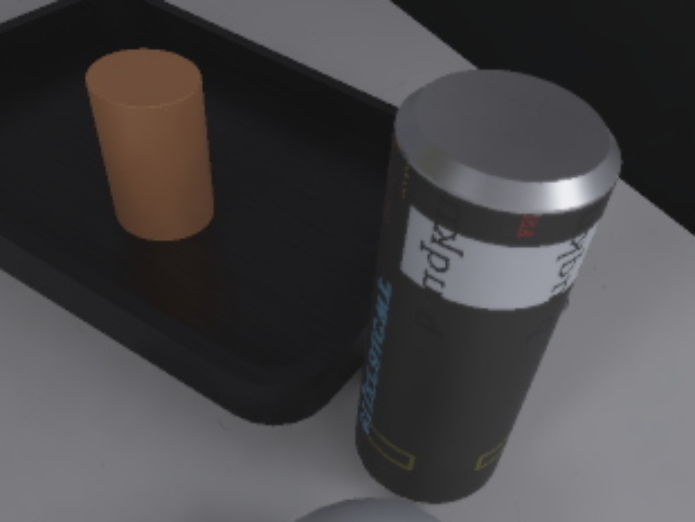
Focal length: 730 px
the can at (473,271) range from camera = 16 cm.
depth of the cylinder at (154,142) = 29 cm.
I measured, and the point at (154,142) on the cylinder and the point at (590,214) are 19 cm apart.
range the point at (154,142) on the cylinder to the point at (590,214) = 19 cm.
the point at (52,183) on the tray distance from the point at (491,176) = 26 cm.
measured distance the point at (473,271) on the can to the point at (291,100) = 27 cm.
